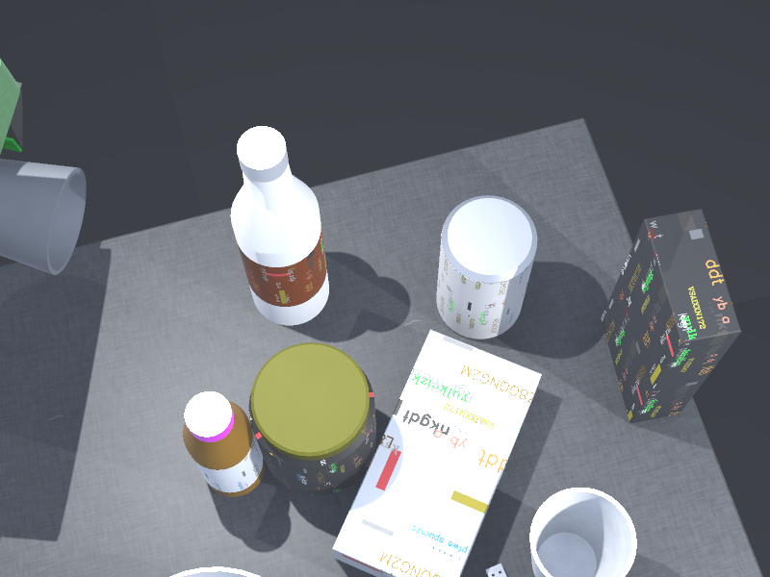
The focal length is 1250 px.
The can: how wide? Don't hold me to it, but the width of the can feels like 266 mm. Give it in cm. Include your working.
Depth ≈ 86.4 cm
Opposite edges: (439, 263), (530, 271)
Size in the image = √((530 - 439)² + (271 - 263)²) = 91 px
Physical size = depth · size in the image / focal length = 86.4 · 91 / 1250 = 6.3 cm
